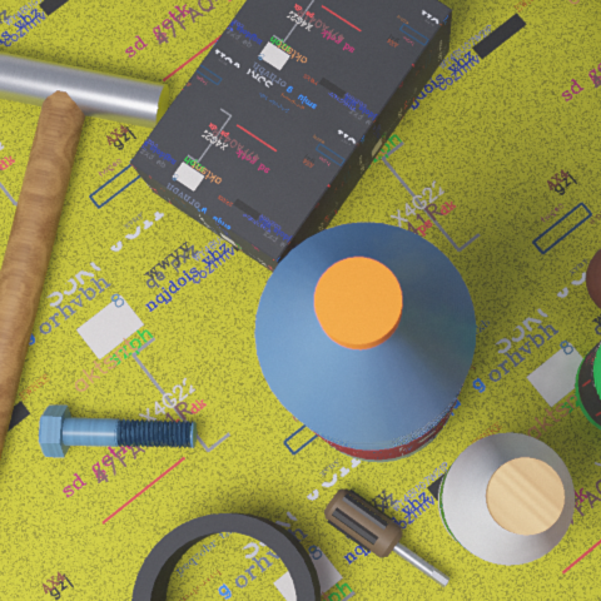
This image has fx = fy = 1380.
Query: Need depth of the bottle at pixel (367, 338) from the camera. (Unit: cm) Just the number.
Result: 46.7
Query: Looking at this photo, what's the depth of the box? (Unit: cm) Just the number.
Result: 72.8
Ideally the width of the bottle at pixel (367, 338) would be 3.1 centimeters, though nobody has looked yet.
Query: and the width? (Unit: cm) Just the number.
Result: 8.6
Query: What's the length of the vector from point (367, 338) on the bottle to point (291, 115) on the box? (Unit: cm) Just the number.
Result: 28.7
